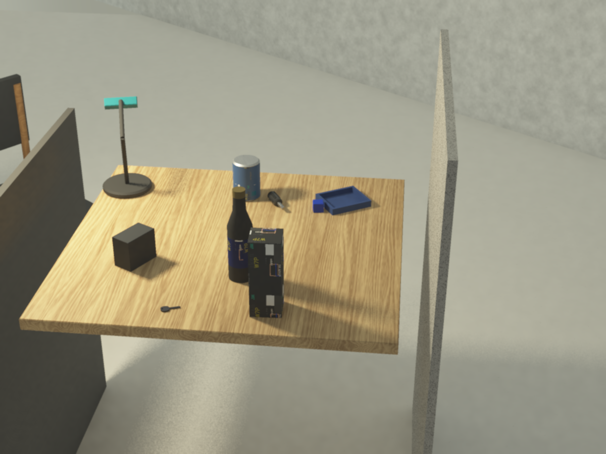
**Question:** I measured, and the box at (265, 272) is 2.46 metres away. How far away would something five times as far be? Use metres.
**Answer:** 12.3 metres

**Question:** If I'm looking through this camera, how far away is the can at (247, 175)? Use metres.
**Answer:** 3.05 metres

